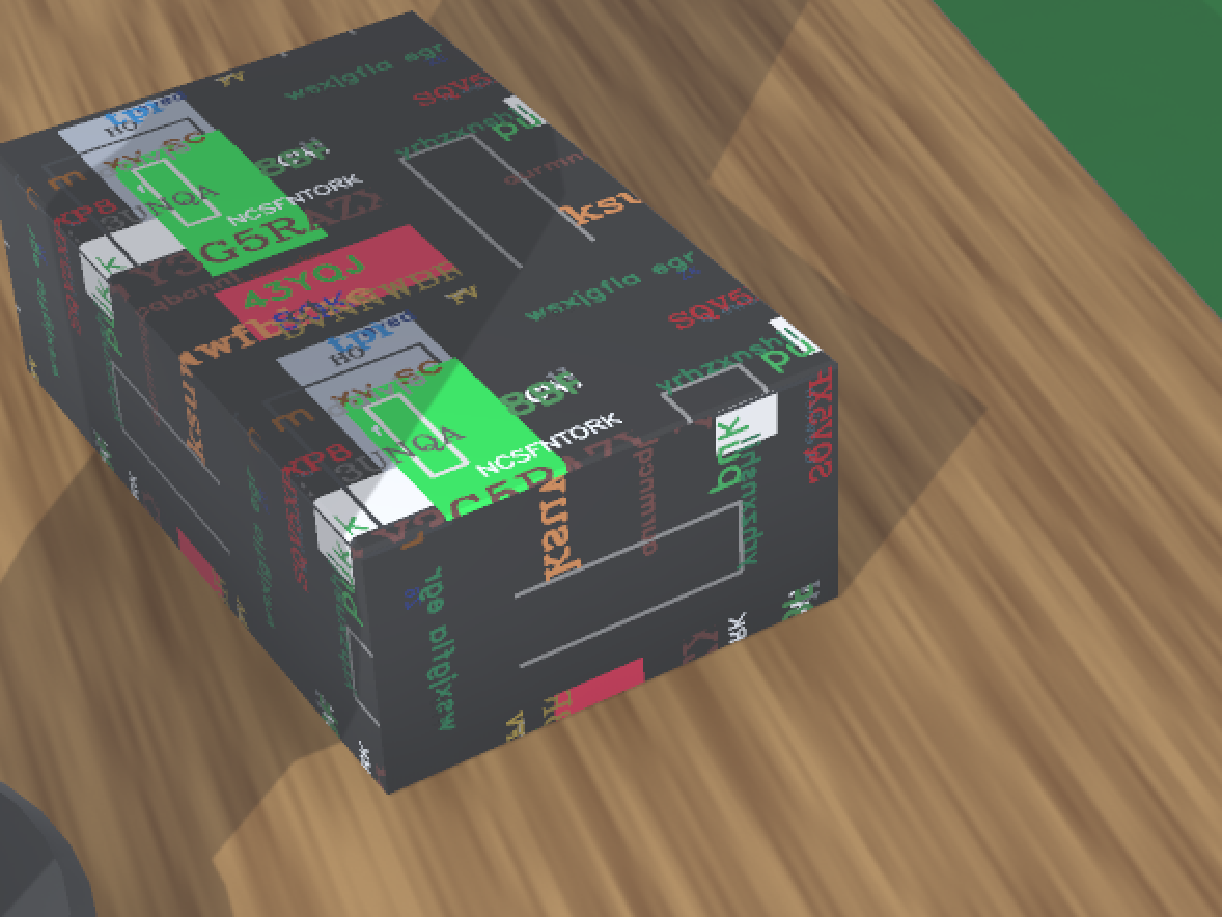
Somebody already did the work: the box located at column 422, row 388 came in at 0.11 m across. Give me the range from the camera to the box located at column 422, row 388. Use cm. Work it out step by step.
True span ≈ 11.0 cm (from the question)
Opposite edges: (190, 561), (627, 191)
Apparent span = √((627 - 190)² + (561 - 191)²) = 573 px
Focal length ≈ 3270 px
Depth = focal length × true span / apparent span = 3270 × 11.0 / 573 = 62.8 cm
